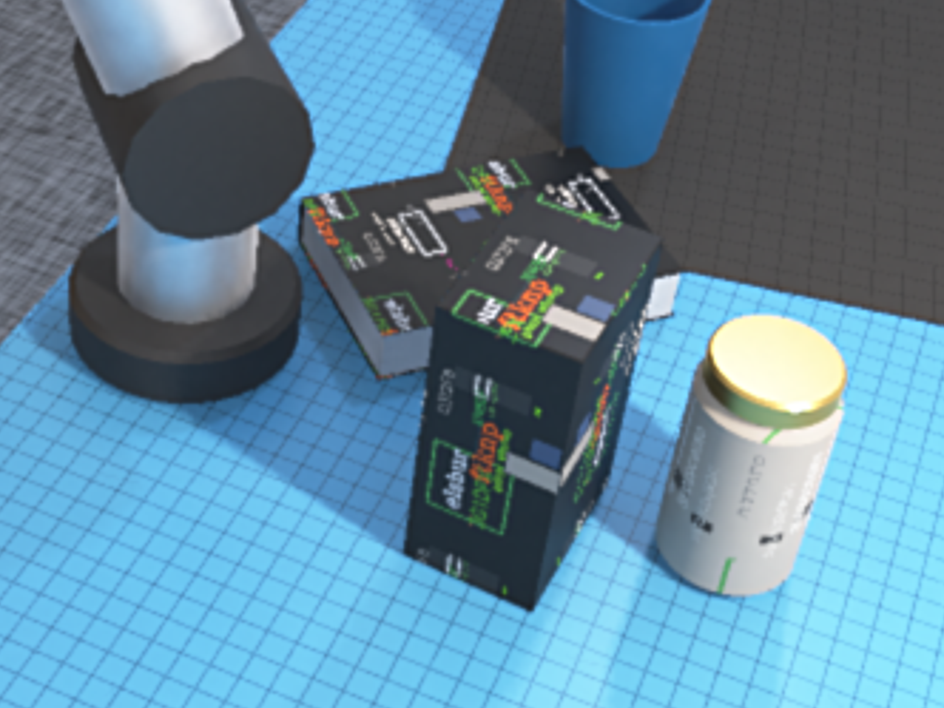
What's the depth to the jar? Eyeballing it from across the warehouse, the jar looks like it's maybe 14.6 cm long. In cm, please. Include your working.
True size ~ 12.9 cm
Endpoints: (709, 589), (790, 320)
Size in pixels = sqrt((790 - 709)**2 + (589 - 320)**2) = 281 px
Focal length ~ 1860 px
Depth = focal length * true size / size in pixels = 1860 * 12.9 / 281 = 85.4 cm
